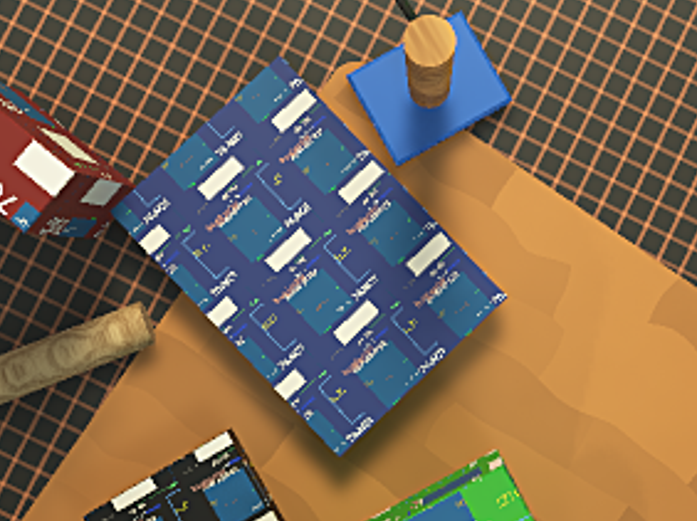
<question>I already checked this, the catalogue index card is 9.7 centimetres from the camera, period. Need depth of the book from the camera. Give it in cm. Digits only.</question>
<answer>98.5</answer>
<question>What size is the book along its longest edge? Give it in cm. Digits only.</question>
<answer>18.2</answer>
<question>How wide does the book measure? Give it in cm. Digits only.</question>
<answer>12.3</answer>
